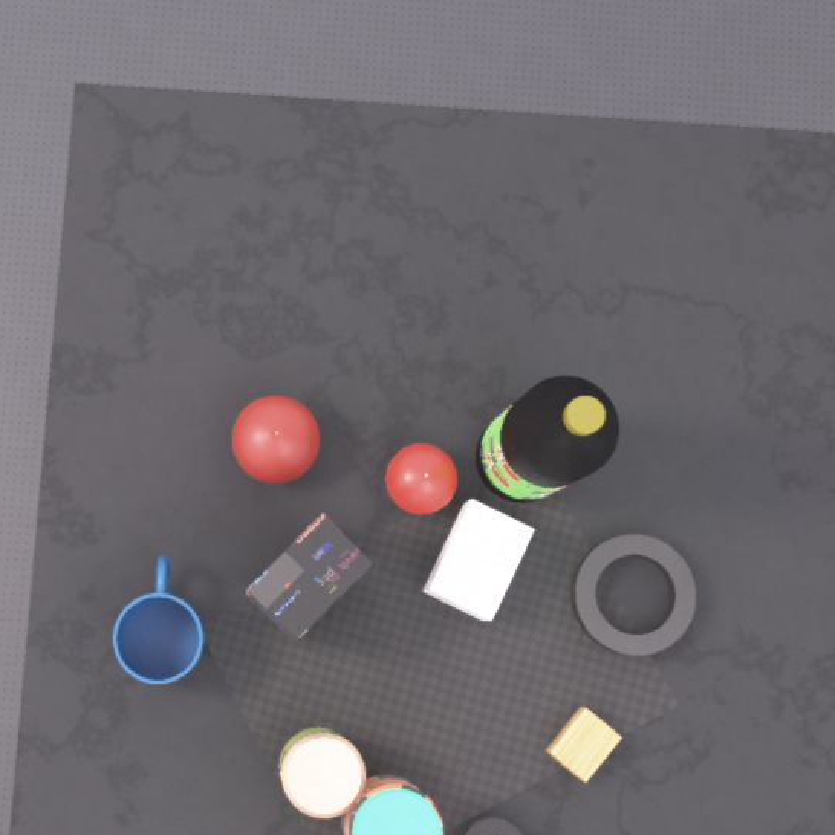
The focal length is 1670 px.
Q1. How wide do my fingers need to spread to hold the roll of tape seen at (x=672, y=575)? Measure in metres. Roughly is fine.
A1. Roughly 0.1m.

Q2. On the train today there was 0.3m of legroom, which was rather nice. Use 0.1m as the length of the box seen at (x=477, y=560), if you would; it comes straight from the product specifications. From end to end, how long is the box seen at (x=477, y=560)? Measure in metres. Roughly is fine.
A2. 0.1m end to end.

